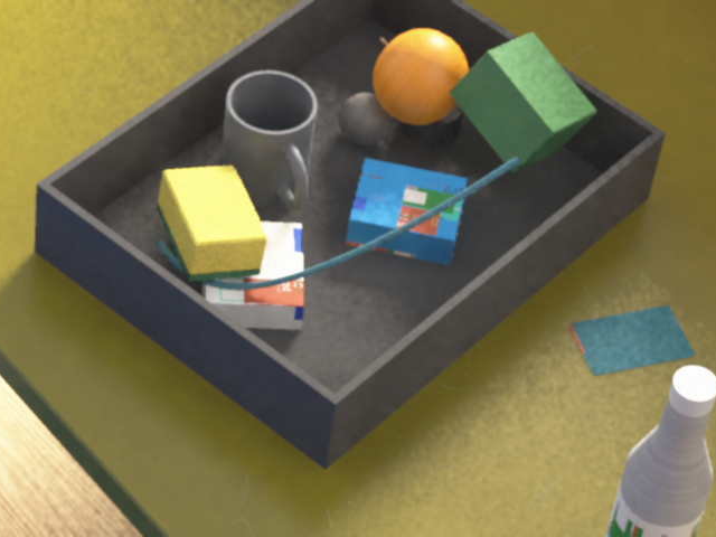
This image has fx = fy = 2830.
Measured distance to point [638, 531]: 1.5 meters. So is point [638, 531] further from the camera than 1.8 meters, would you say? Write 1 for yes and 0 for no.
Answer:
0
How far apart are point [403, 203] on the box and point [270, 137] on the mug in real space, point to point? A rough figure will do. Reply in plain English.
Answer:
The 3D distance between point [403, 203] on the box and point [270, 137] on the mug comes to 0.1 meters.
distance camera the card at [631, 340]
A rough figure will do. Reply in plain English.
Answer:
Along the camera's viewing axis, the card at [631, 340] is 1.7 meters out.
